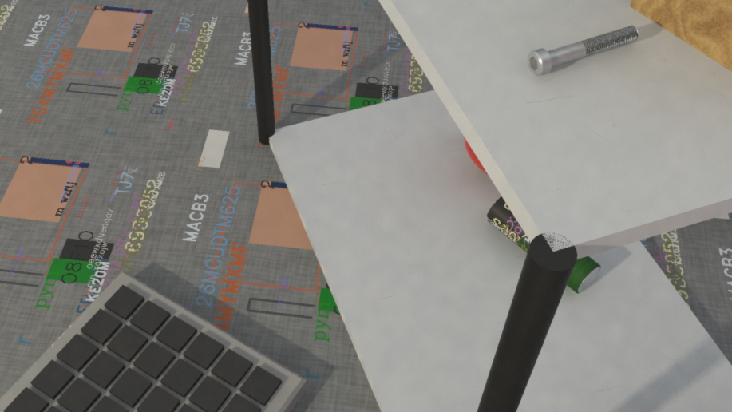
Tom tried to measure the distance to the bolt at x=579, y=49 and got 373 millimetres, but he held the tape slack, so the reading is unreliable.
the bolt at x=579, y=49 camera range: 257 millimetres.
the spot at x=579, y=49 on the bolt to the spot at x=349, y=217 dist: 289 millimetres.
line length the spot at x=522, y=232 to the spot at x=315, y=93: 192 millimetres.
